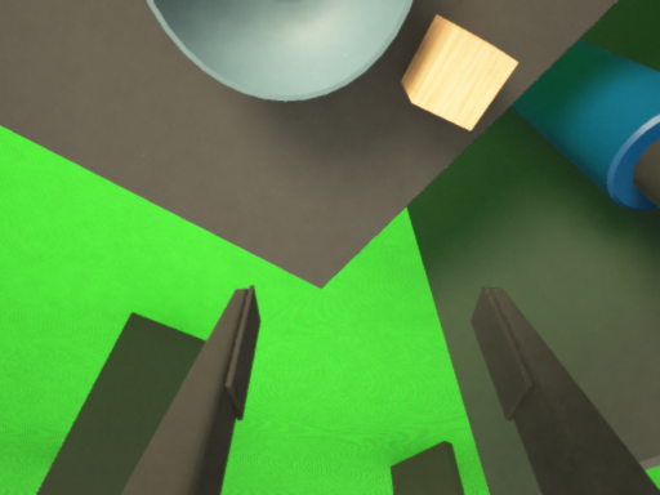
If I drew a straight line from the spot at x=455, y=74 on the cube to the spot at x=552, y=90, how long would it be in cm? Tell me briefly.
Around 20.7 centimetres.
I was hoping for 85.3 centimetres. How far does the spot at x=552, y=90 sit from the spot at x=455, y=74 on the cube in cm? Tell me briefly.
Estimated: 20.7 centimetres.
